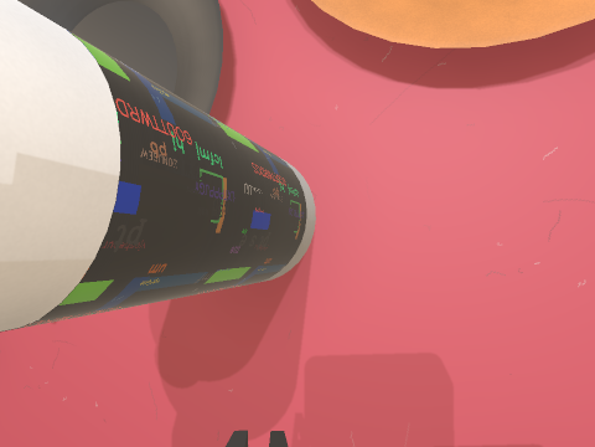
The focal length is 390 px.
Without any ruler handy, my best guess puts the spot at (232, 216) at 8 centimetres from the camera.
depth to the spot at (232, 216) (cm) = 11.4
